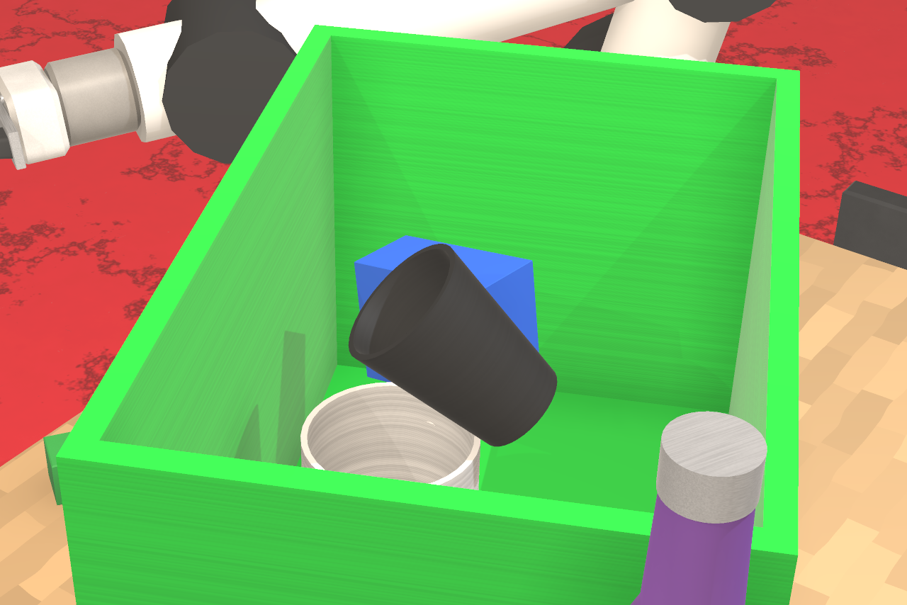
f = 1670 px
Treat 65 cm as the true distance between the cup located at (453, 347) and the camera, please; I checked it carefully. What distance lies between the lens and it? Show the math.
Depth ≈ 65.0 cm (as stated)
No estimate is needed, so the answer is 65.0 cm.
